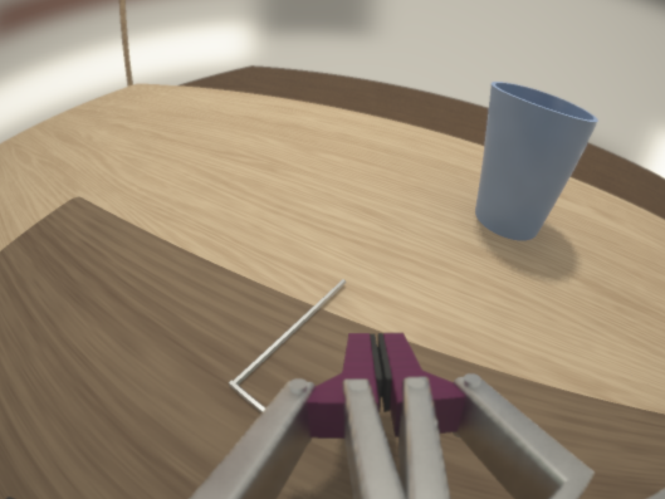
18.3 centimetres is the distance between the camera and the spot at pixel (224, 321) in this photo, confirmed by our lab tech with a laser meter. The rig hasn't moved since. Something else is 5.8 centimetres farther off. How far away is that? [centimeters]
24.1
